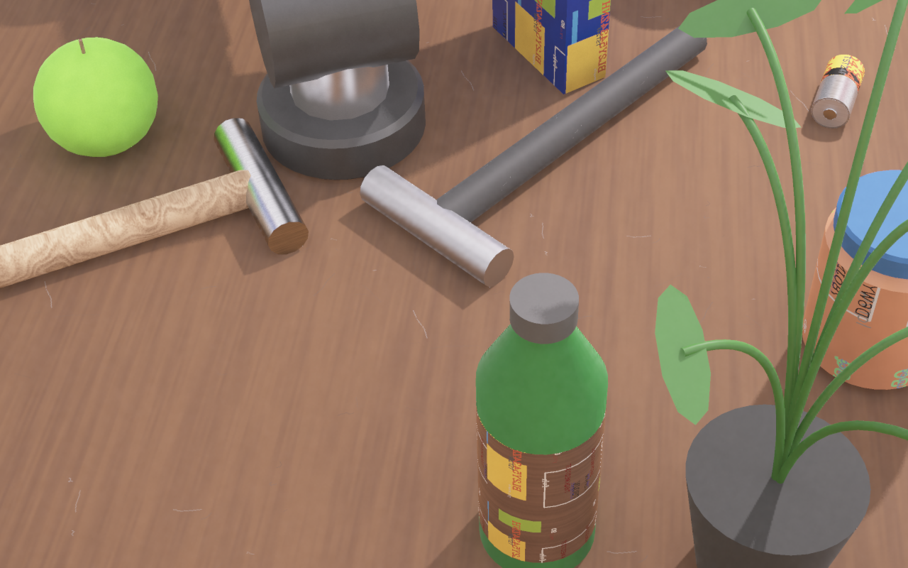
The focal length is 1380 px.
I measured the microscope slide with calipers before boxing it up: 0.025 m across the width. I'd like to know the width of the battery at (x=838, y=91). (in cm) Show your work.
Depth: about 92.9 cm
Edges: (819, 85), (856, 97)
Size in pixels = sqrt((856 - 819)^2 + (97 - 85)^2) = 39 px
Real size = depth * size in pixels / focal length = 92.9 * 39 / 1380 = 2.6 cm
